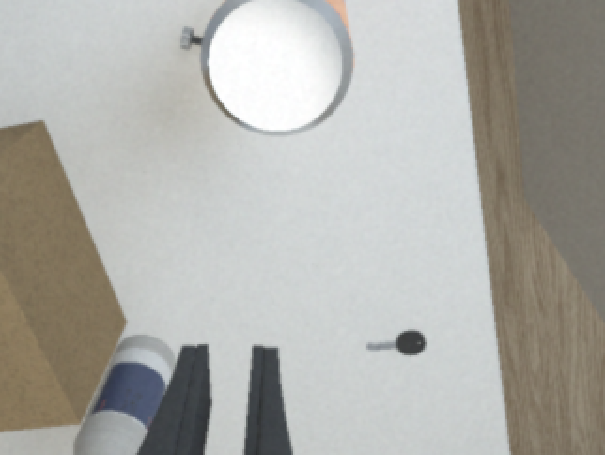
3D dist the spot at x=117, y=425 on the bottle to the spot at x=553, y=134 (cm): 94.8
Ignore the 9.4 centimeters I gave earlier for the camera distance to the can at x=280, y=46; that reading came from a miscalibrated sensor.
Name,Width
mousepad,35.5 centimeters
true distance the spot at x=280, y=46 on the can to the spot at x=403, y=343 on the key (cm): 28.2
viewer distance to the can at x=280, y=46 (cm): 19.5
